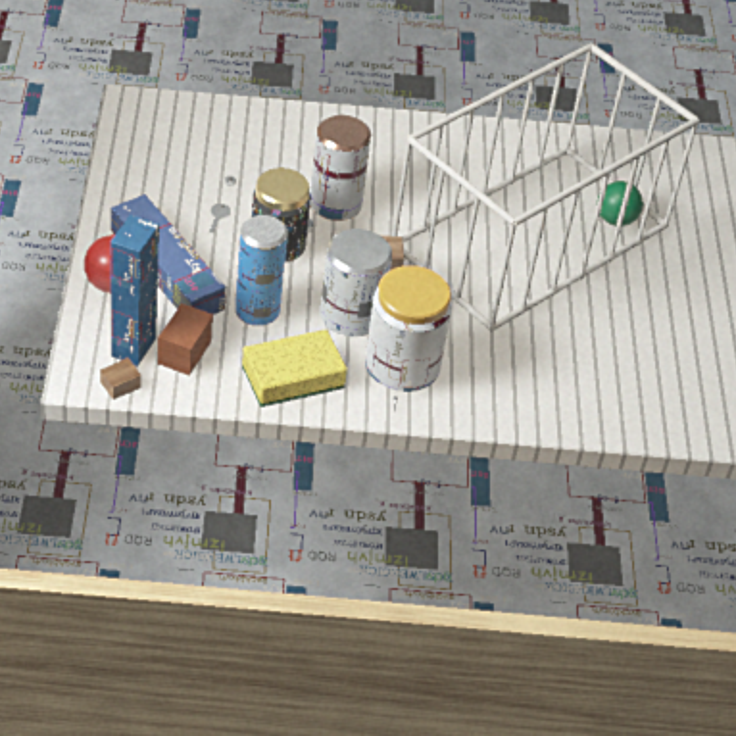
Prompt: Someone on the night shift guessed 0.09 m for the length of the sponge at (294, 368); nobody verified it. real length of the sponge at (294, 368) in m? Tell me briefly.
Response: 0.11 m, roughly.

